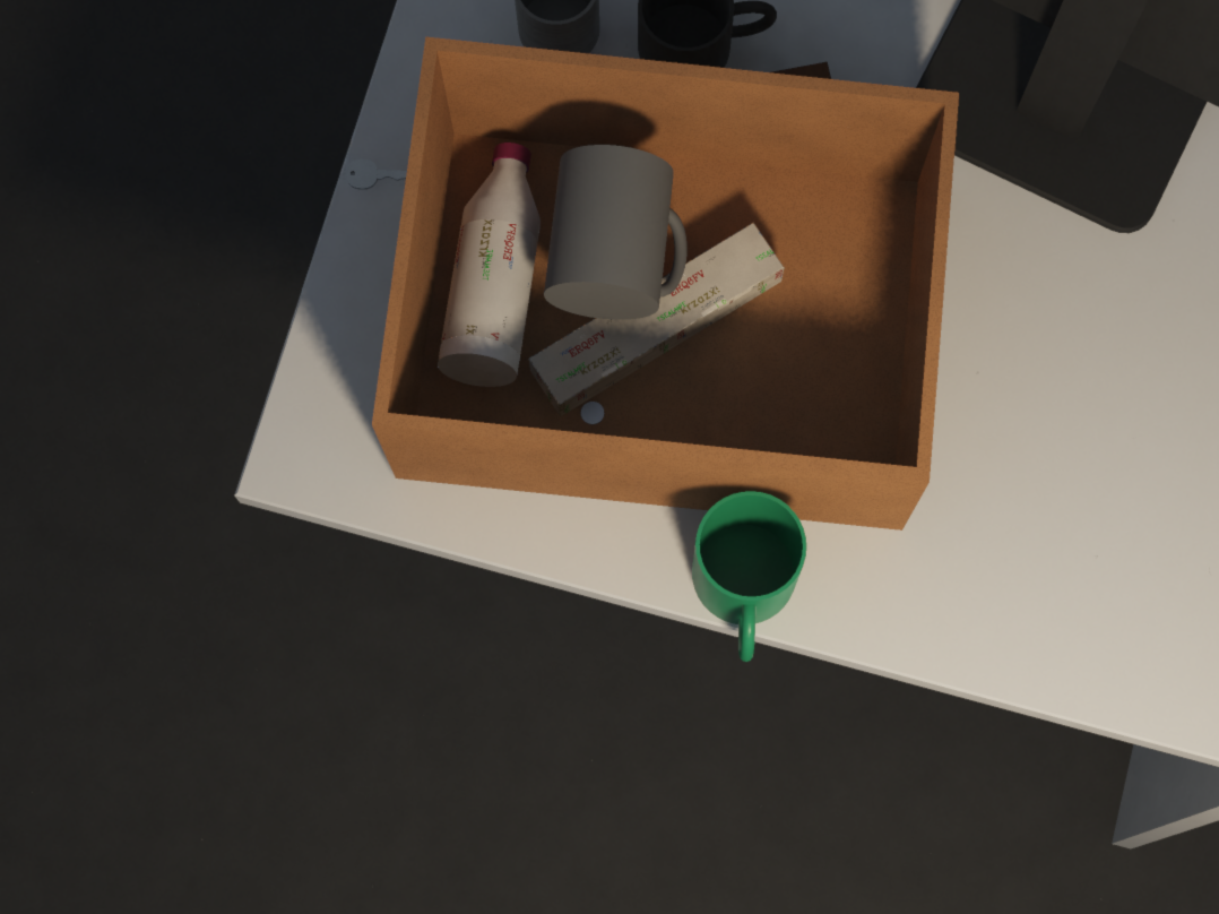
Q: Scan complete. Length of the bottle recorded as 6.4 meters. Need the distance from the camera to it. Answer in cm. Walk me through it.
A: 6.4 meters can't be right, so I'll go by the picture.
Actual span ≈ 20.0 cm
Edges: (474, 385), (514, 144)
Span in pixels = √((514 − 474)² + (385 − 144)²) = 244 px
Focal length ≈ 2290 px
Depth = focal length × actual span ÷ span in pixels = 2290 × 20.0 ÷ 244 = 187.7 cm
